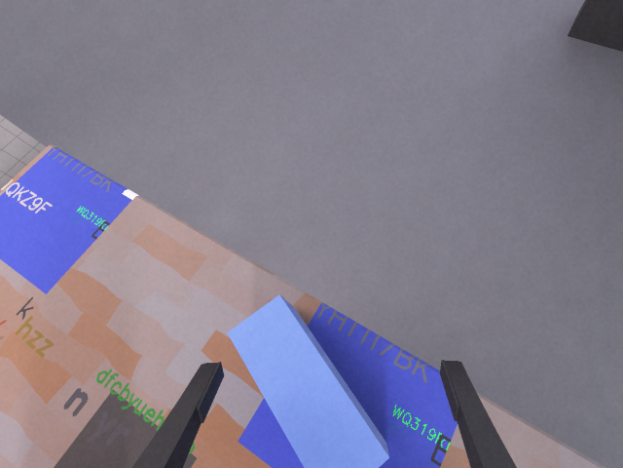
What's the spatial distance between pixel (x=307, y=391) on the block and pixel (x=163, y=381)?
~11 cm
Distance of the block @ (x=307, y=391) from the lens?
~17 cm
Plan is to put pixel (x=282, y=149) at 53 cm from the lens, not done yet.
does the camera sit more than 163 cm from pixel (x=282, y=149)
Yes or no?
No
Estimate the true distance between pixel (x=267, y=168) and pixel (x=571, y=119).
~104 cm
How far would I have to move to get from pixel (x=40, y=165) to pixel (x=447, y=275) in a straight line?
~85 cm
